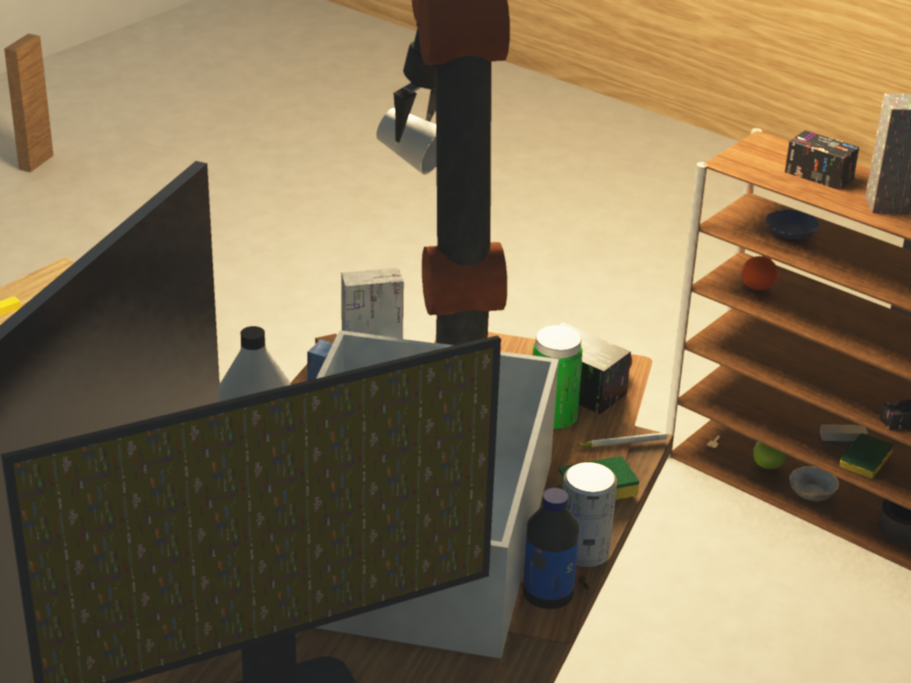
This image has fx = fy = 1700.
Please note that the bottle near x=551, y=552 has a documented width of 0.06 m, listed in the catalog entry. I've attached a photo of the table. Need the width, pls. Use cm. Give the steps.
Real span ~ 6.0 cm (from the question)
No estimate is needed, so the answer is 6.0 cm.
